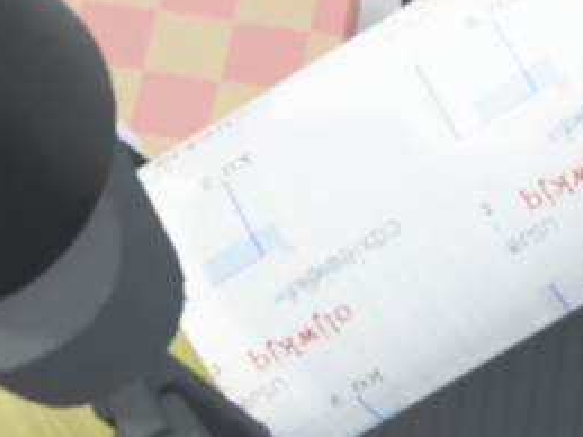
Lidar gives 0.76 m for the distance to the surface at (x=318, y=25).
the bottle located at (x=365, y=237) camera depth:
0.537 m
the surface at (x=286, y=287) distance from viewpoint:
0.54 m
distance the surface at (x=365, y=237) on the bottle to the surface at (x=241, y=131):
0.043 m
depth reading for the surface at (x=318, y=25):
0.76 m
